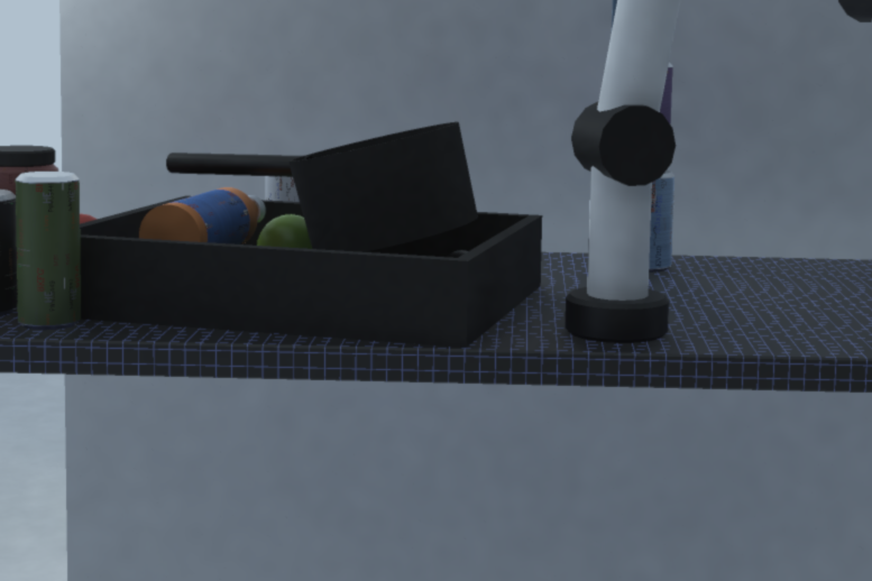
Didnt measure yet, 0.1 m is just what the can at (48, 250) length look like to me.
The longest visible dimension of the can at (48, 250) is 0.14 m.
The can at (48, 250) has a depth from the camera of 1.3 m.
